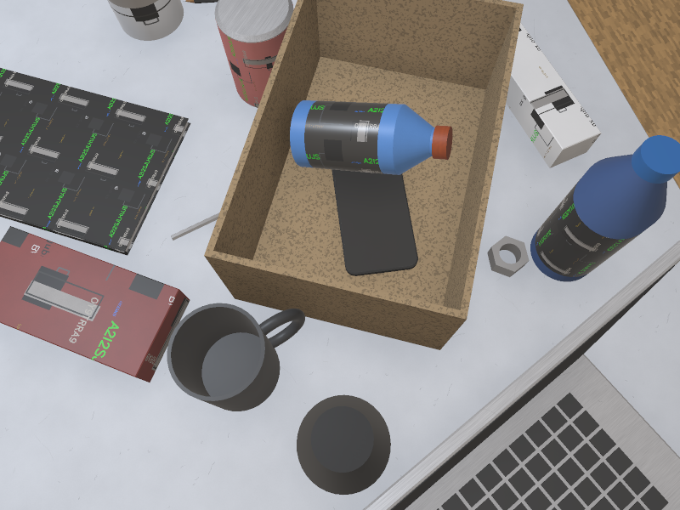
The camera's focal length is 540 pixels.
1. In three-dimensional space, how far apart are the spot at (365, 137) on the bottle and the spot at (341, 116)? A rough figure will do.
About 0.03 meters
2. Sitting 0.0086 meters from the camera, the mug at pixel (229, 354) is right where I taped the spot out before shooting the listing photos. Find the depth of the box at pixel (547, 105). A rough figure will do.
About 0.55 meters
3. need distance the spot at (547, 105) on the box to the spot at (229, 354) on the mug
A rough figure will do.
About 0.4 meters
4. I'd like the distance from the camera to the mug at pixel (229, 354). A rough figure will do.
It looks closer to 0.5 meters, so I'd double-check that 0.0086 meters.
